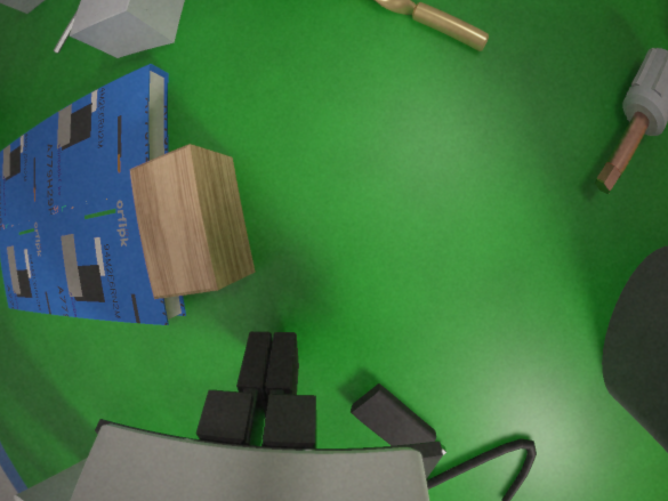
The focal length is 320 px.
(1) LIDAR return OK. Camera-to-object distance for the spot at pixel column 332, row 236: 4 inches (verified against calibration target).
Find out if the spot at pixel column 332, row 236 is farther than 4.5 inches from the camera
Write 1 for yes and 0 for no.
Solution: 0
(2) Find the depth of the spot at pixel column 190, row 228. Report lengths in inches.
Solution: 3.1 inches
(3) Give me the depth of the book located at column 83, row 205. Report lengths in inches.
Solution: 4 inches
